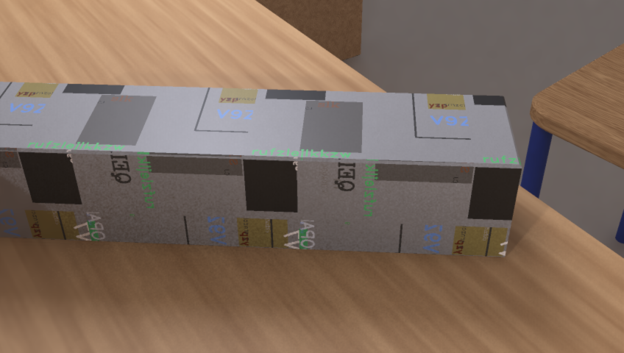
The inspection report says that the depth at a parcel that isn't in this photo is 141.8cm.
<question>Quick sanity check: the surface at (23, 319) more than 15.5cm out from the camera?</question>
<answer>yes</answer>
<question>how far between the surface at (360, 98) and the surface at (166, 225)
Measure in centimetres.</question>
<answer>7.5</answer>
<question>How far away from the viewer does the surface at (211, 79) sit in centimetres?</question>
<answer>33.8</answer>
